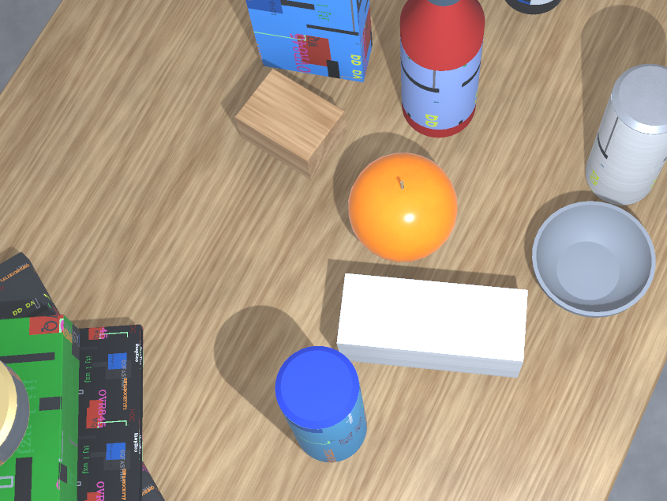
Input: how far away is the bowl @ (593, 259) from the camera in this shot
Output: 33.9 inches
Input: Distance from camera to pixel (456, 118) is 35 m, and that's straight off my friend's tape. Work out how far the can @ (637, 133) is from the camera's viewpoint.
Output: 29.9 inches
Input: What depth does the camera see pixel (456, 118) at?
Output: Roughly 34.7 inches. The 35 m figure must have the wrong number or unit.
